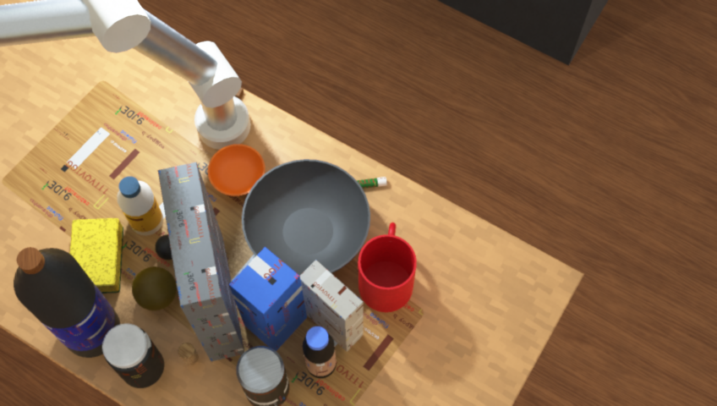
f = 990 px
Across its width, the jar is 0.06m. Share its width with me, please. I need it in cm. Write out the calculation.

Actual size = 6.0 cm (your figure)
No estimate is needed, so the answer is 6.0 cm.
